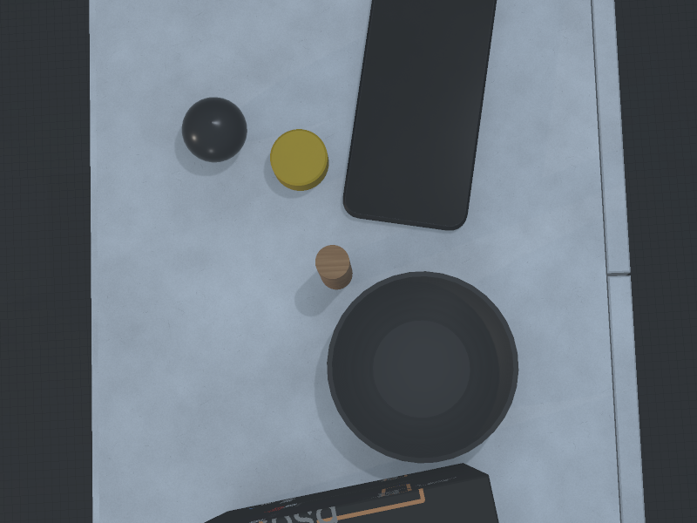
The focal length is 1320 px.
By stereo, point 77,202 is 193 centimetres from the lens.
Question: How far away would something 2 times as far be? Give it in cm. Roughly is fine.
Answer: 386

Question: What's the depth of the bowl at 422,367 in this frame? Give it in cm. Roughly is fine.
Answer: 72

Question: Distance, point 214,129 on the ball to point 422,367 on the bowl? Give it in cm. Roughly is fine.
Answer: 17

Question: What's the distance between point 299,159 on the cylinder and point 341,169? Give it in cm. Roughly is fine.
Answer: 3

